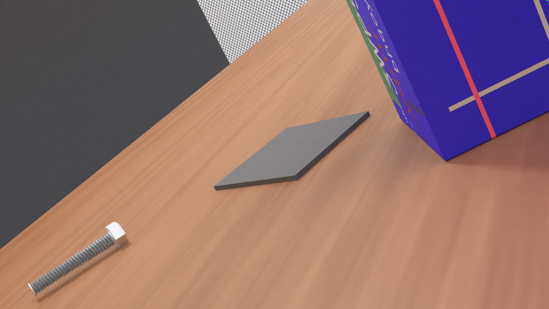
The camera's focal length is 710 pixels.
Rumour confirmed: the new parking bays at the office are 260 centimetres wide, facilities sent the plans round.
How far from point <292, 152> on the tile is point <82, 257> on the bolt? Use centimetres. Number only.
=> 9.2
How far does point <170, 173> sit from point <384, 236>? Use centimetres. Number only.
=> 19.6
